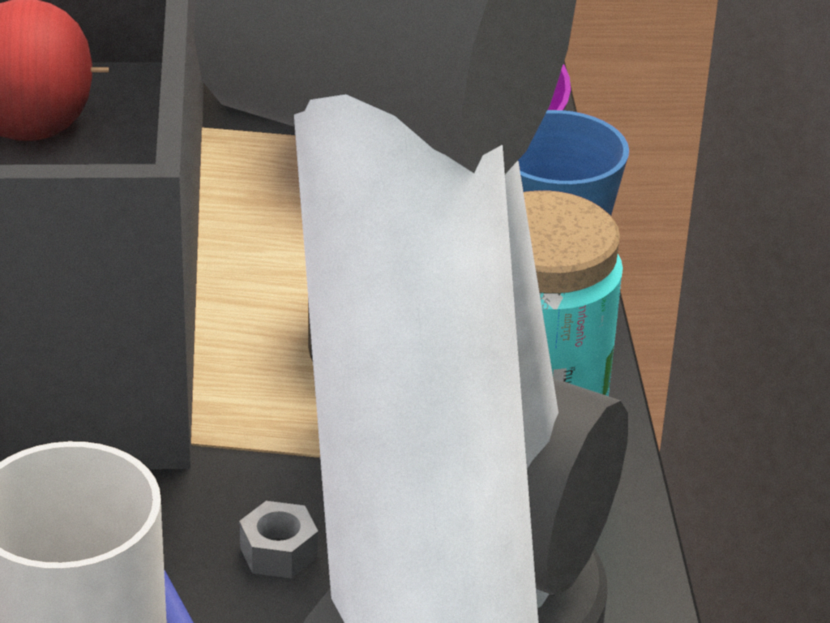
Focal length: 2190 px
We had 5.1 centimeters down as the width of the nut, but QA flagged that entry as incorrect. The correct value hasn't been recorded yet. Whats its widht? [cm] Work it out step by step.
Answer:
Depth ≈ 101.4 cm
Edge pixels: (240, 539), (317, 539)
Apparent size = 317 - 240 = 77 px
Actual size = depth · apparent size / focal length = 101.4 · 77 / 2190 = 3.6 cm
